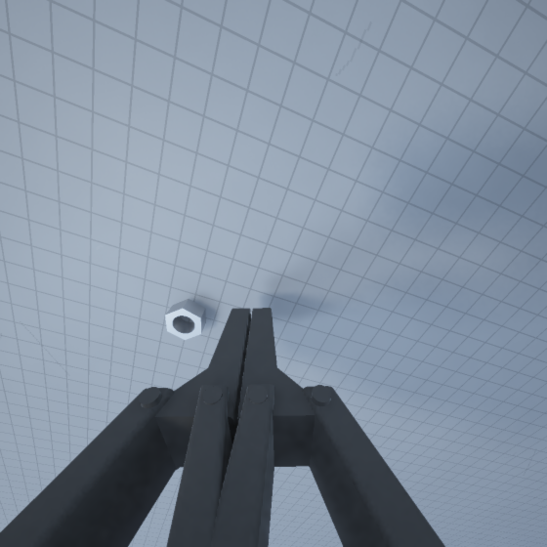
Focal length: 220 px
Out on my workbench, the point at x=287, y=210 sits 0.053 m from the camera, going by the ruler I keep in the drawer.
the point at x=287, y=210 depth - 0.053 m.
